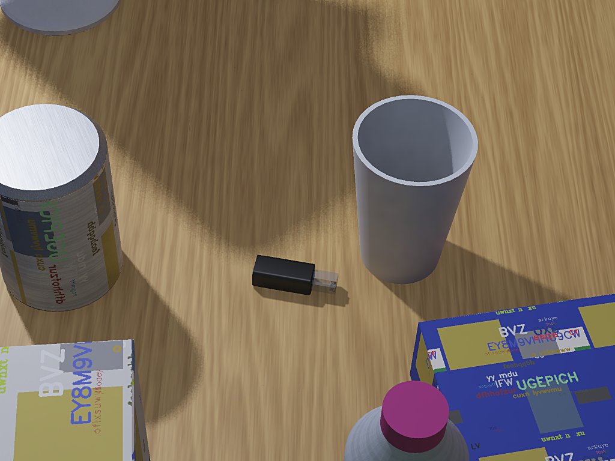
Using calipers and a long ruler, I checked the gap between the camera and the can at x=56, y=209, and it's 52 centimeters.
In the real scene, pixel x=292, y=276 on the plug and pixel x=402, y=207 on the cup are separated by 7 centimeters, point to point.
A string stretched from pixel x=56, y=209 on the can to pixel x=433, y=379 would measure 17 centimeters.
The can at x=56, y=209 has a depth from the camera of 52 centimeters.
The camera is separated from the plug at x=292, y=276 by 58 centimeters.
